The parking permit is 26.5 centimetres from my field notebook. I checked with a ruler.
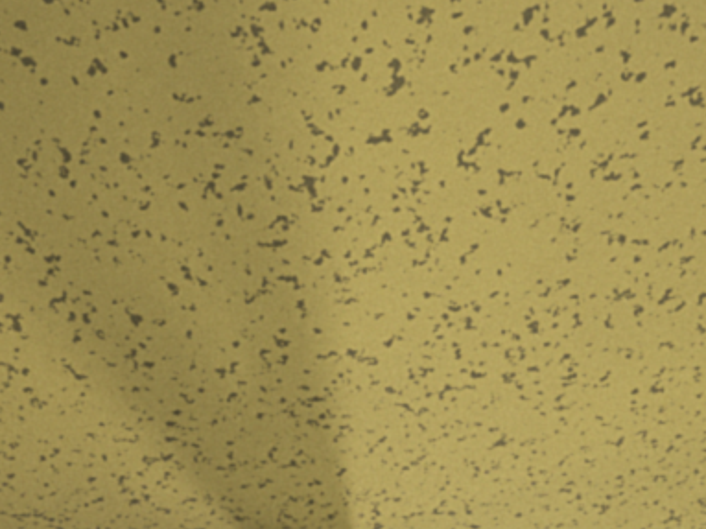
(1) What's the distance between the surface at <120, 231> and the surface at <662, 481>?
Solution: around 9.4 centimetres
